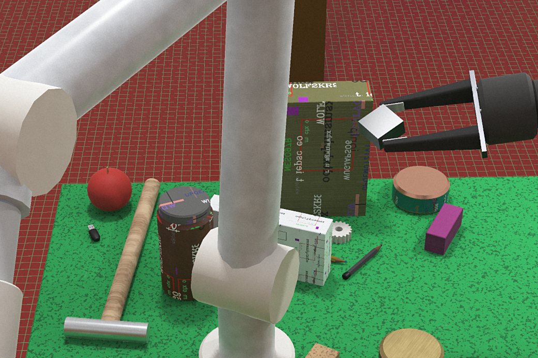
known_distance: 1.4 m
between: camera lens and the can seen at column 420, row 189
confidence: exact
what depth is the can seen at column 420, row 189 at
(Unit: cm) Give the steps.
Distance from the camera = 140.0 cm (as stated)
So the depth is 140.0 cm.
